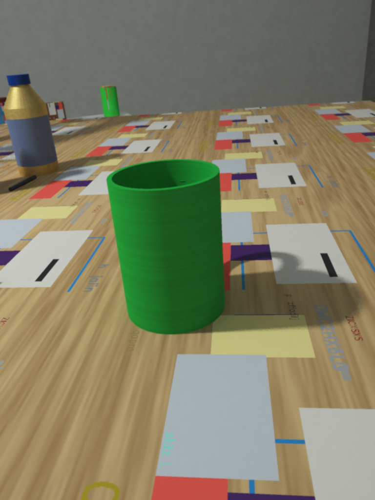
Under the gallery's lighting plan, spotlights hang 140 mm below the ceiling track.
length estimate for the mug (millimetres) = 111
